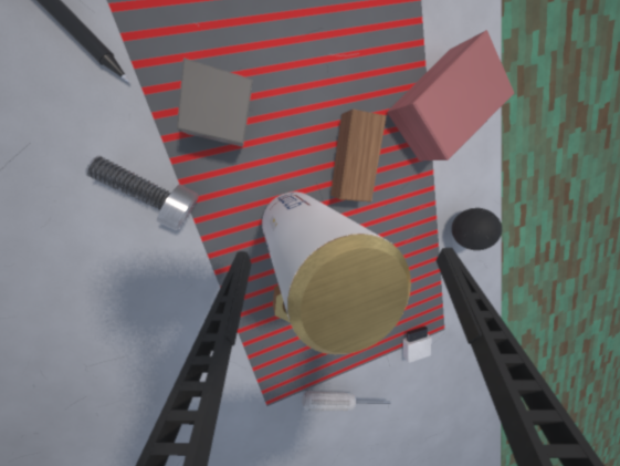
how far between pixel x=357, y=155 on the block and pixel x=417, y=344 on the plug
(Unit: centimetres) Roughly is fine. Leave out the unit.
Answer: 22
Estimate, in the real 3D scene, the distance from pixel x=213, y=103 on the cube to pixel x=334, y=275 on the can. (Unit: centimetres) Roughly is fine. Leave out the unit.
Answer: 13
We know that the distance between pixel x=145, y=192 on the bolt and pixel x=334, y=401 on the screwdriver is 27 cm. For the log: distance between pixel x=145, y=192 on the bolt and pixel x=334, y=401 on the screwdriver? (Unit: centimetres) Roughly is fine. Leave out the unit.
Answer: 27
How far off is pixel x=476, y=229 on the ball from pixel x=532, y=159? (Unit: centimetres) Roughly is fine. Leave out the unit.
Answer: 132
